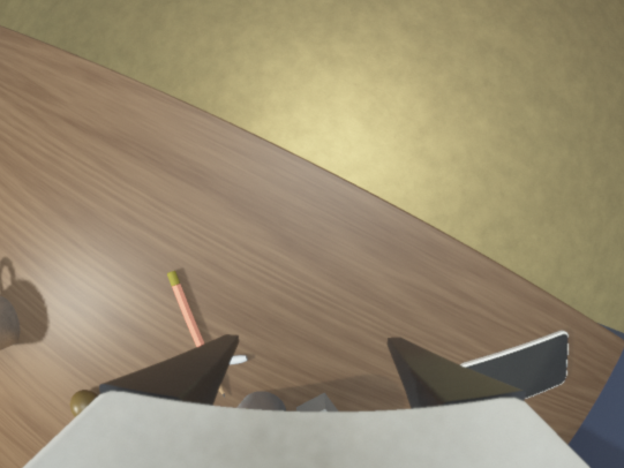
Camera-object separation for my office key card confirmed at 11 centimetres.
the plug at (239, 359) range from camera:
34.6 centimetres
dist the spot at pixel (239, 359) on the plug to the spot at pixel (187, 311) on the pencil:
7.2 centimetres
